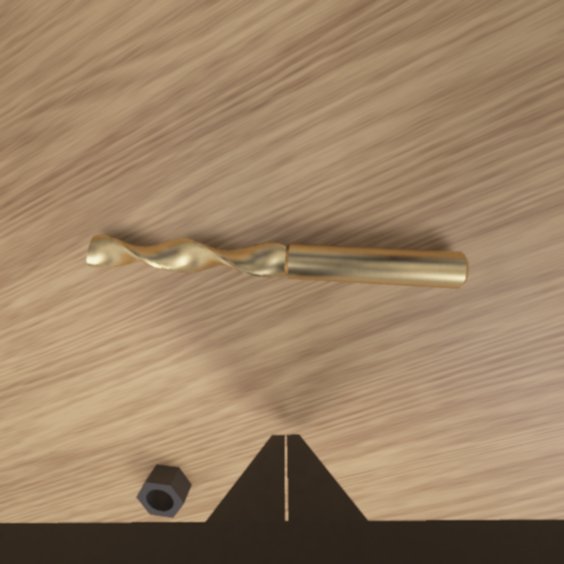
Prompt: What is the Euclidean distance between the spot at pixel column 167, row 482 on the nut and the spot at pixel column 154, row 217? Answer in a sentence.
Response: Taking depth into account, the spot at pixel column 167, row 482 on the nut and the spot at pixel column 154, row 217 are 11.4 centimetres apart.

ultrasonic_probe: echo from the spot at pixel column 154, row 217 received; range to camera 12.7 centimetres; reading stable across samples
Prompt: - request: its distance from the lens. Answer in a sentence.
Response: The camera is separated from the spot at pixel column 154, row 217 by 12.7 centimetres.

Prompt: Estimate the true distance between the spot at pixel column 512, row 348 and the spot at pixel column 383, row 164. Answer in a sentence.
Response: The Euclidean distance from the spot at pixel column 512, row 348 to the spot at pixel column 383, row 164 measures 8 centimetres.

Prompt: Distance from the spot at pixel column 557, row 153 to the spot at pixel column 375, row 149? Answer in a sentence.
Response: The vector from the spot at pixel column 375, row 149 to the spot at pixel column 557, row 153 has a length of 5.3 centimetres.

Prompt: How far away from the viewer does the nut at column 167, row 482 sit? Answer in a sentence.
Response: Measured from the camera, the nut at column 167, row 482 is 15.6 centimetres away.

